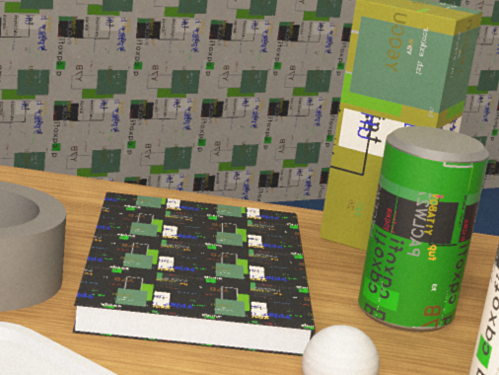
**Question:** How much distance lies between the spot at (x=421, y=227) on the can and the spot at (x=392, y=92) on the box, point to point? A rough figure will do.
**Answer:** 0.15 metres

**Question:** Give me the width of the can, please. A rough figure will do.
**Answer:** 0.06 metres

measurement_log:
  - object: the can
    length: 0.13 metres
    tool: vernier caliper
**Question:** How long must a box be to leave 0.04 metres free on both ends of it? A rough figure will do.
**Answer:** 0.21 metres

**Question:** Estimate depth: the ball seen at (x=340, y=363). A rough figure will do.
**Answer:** 0.65 metres

